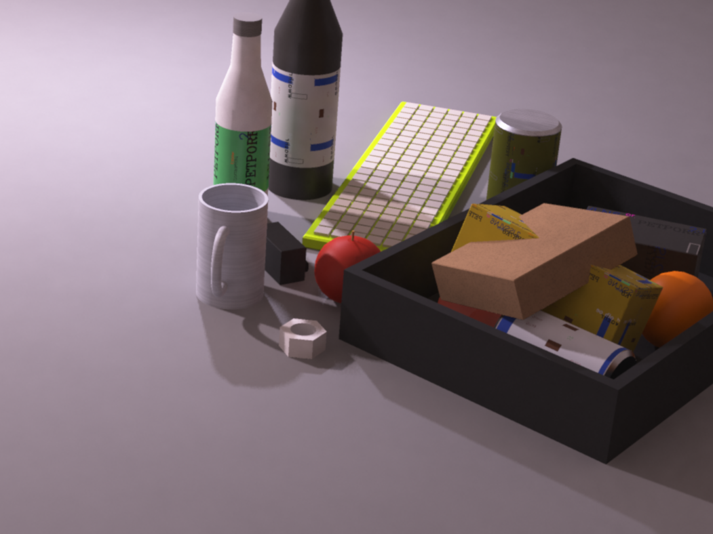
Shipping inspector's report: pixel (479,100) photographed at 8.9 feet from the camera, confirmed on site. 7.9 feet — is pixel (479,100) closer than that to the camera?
No.
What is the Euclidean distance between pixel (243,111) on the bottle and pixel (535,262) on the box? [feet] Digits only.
1.6
